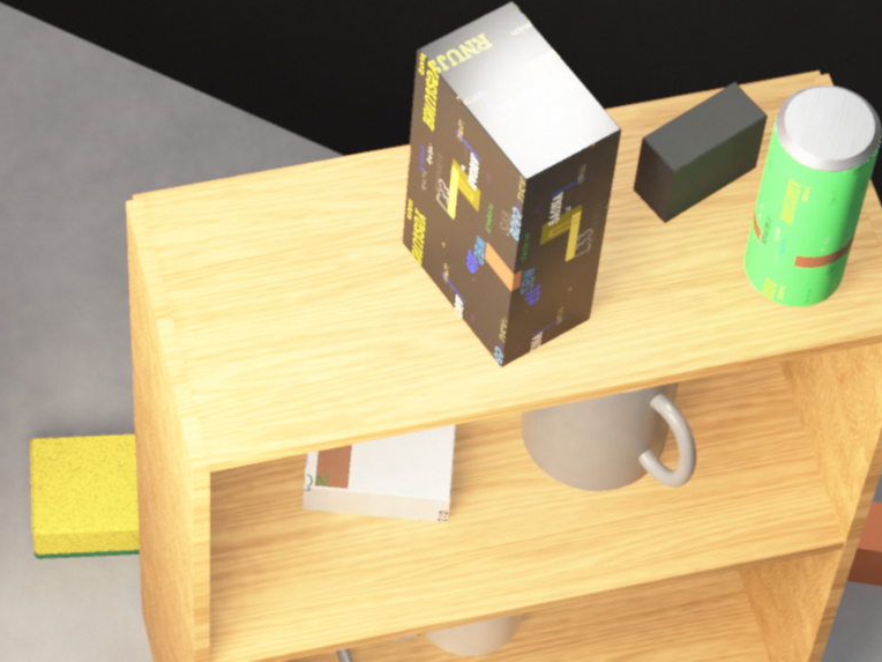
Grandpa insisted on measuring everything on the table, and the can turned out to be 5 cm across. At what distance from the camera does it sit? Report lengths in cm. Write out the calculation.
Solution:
Physical size ≈ 5.0 cm (from the question)
Edge pixels: (761, 182), (860, 210)
Apparent size = √((860 - 761)² + (210 - 182)²) = 103 px
Focal length ≈ 3440 px
Distance from the camera = focal length × physical size / apparent size = 3440 × 5.0 / 103 = 167.0 cm
